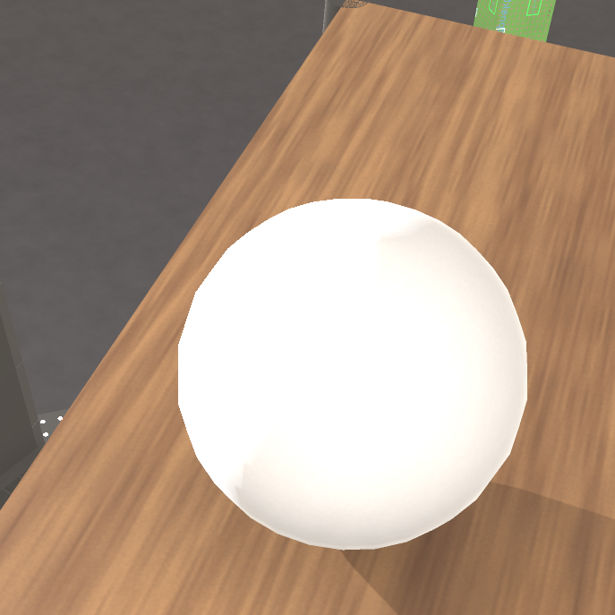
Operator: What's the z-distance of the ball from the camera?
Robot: About 185 mm.
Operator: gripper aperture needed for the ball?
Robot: About 62 mm.
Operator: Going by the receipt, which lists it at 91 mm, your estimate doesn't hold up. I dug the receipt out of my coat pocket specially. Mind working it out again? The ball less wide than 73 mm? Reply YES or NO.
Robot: NO.
